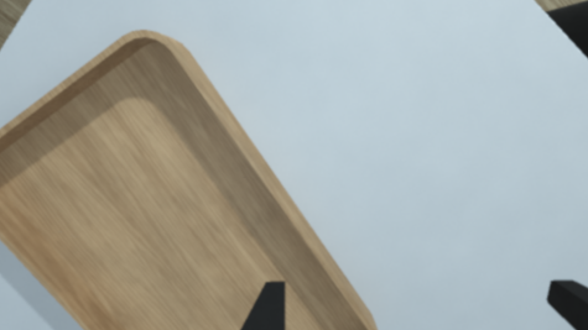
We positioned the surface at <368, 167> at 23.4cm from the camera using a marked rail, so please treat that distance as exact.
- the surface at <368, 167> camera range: 23.4cm
